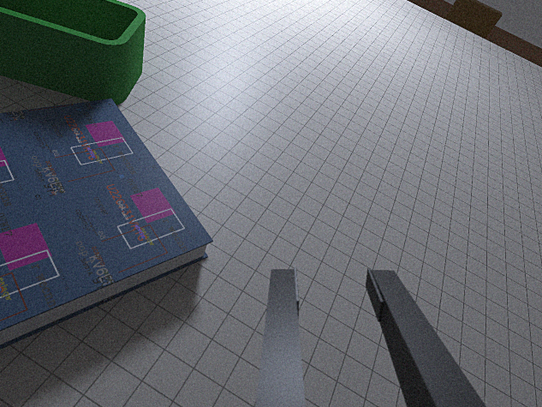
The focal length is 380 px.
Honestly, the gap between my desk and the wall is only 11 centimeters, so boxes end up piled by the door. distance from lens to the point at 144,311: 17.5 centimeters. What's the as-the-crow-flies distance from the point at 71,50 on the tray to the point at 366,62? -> 32.8 centimeters
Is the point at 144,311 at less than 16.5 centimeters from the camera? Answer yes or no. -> No
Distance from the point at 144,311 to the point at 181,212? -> I get 5.2 centimeters.
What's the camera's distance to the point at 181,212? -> The camera is 20 centimeters from the point at 181,212.
